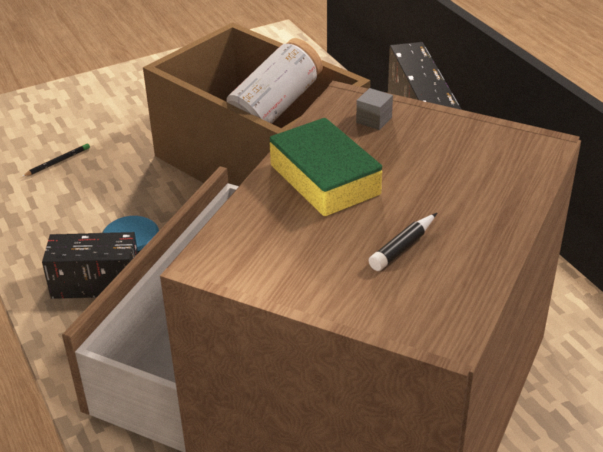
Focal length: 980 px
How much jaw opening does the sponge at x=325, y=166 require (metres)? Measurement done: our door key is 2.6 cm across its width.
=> 0.082 m
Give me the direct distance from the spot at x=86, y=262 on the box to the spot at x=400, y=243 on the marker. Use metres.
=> 0.552 m
